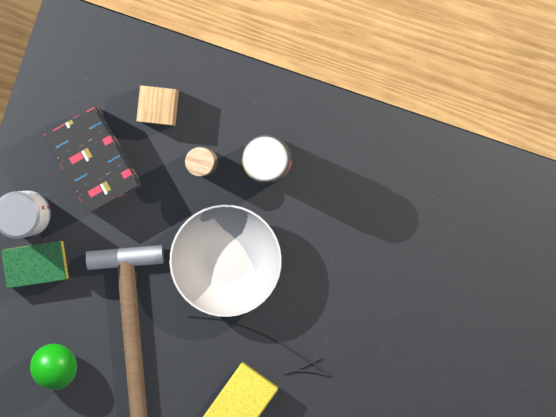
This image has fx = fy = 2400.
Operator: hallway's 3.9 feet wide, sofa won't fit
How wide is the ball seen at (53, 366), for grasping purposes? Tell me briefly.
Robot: Probably around 0.2 feet.
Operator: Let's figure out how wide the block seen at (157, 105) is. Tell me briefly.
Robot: About 0.2 feet across.
